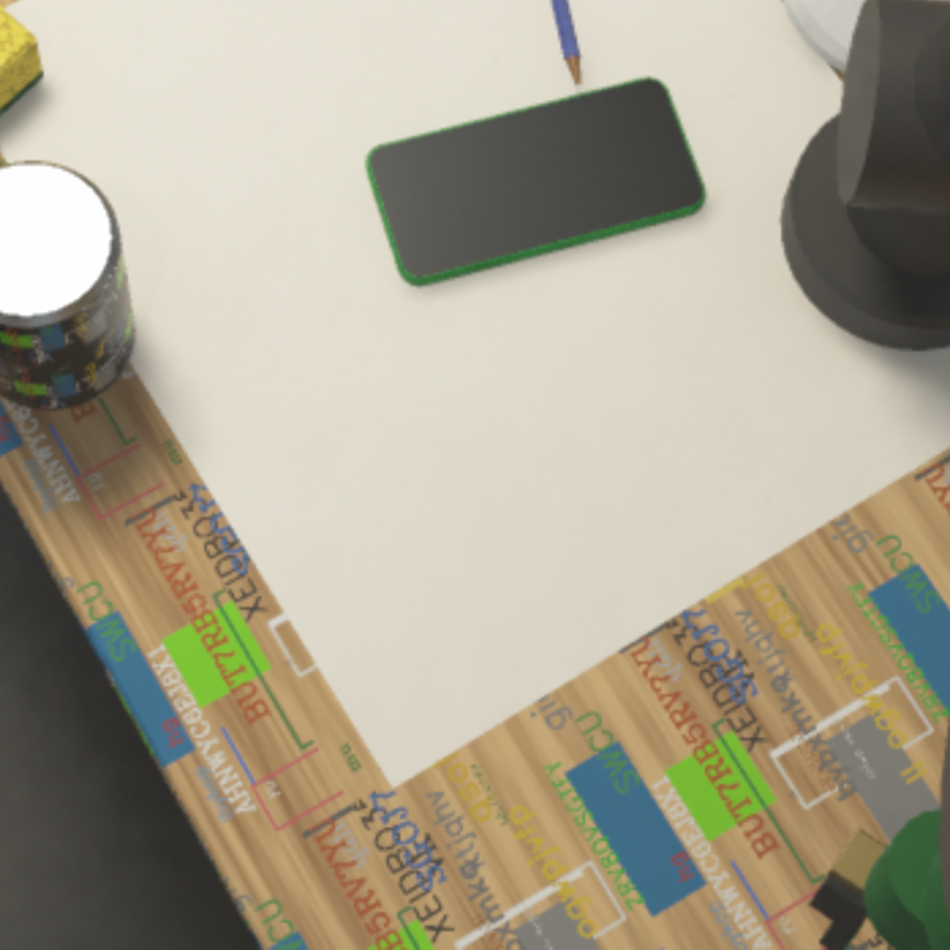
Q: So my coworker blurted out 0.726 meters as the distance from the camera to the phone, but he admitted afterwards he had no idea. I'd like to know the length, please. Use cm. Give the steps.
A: Depth ≈ 117.0 cm
Edges: (381, 220), (686, 140)
Apparent size = √((686 - 381)² + (220 - 140)²) = 315 px
Focal length ≈ 2550 px
Real size = depth × apparent size / focal length = 117.0 × 315 / 2550 = 14.5 cm
